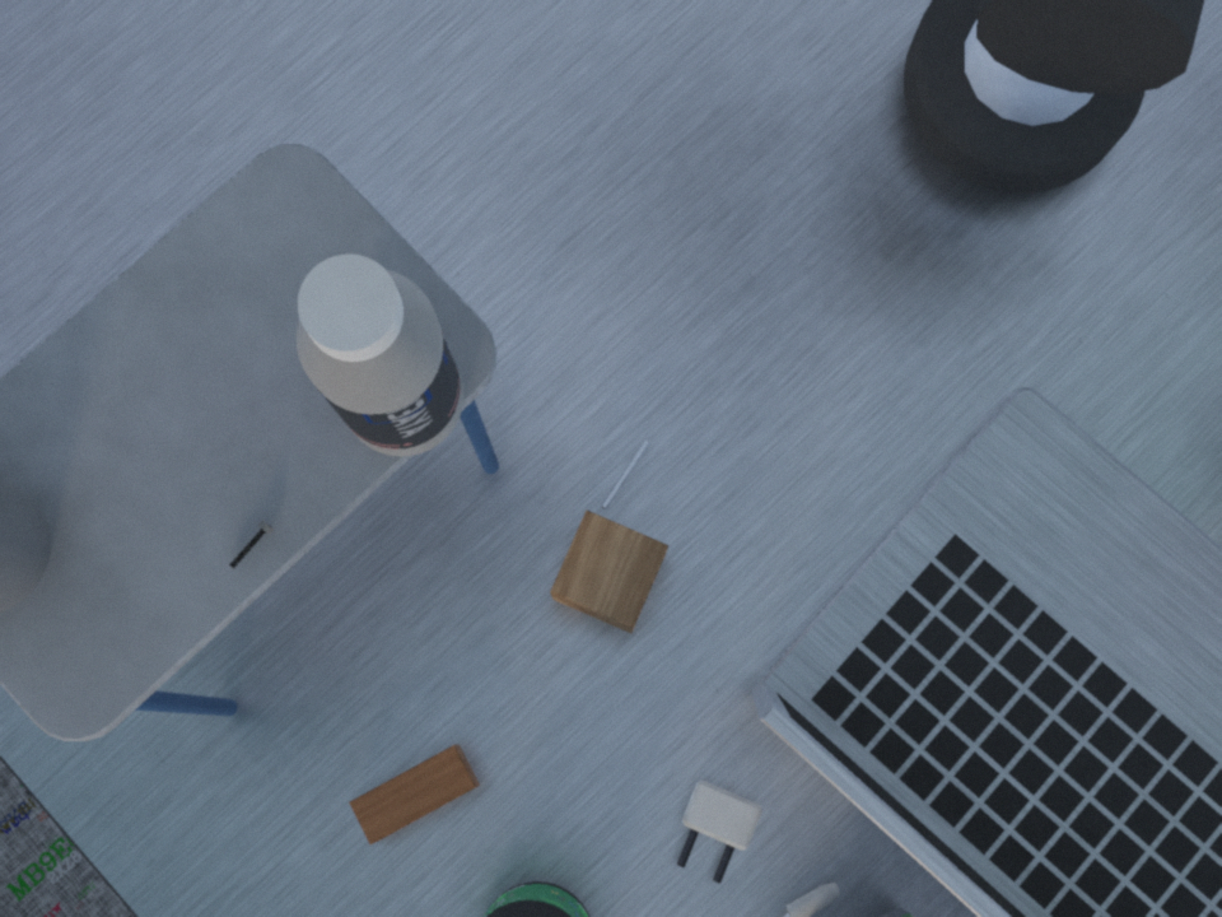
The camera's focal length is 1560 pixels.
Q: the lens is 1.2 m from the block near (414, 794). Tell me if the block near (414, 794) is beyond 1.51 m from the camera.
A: no
